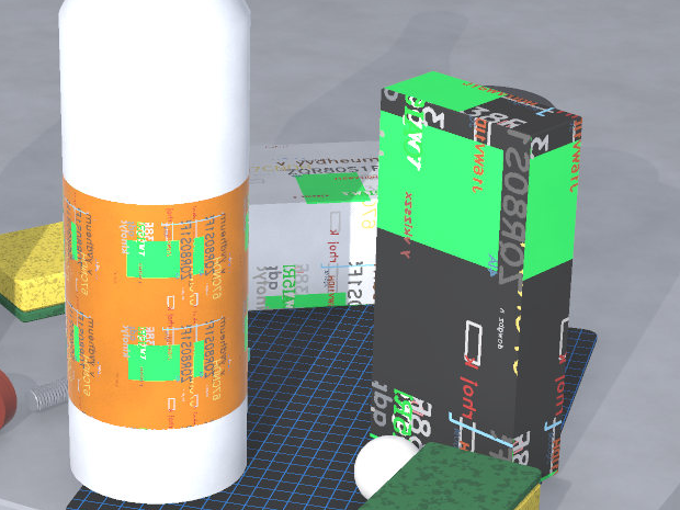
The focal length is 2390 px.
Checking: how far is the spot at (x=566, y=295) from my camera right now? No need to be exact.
114 centimetres

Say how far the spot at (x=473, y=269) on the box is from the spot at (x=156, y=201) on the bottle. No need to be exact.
16 centimetres

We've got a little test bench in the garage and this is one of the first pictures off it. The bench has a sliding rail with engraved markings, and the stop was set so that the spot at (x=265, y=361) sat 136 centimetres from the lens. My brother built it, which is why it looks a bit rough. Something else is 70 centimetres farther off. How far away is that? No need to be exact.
206 centimetres

